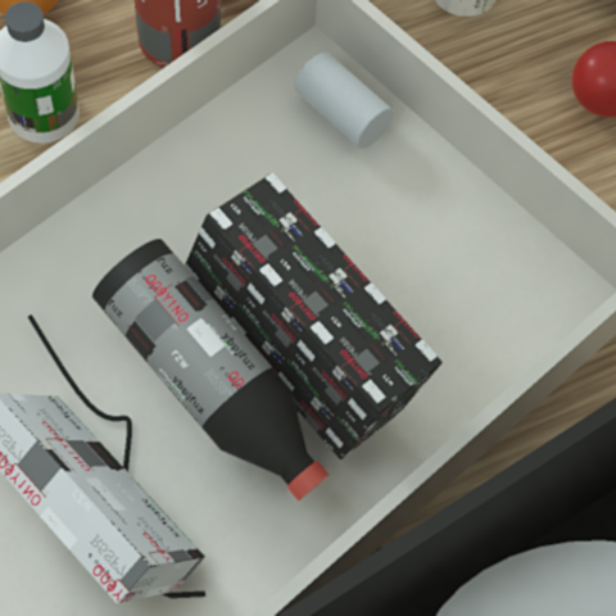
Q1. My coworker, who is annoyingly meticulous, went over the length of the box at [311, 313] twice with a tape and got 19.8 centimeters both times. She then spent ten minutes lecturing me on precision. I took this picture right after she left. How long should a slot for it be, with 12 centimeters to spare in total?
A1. It works out to 31.8 centimeters.

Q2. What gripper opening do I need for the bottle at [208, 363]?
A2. 6.5 centimeters

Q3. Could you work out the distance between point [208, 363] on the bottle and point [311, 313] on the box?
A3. I get 8.1 centimeters.

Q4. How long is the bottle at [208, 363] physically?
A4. It's 21.2 centimeters long.

